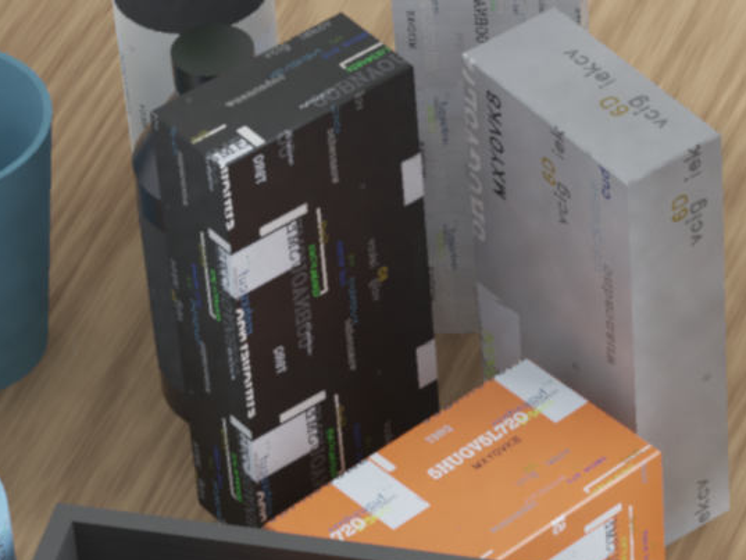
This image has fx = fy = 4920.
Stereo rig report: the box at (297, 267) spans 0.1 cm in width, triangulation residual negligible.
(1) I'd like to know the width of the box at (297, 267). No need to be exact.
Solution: I think there's been a mix-up: it looks like 0.1 meters, not 0.1 cm.
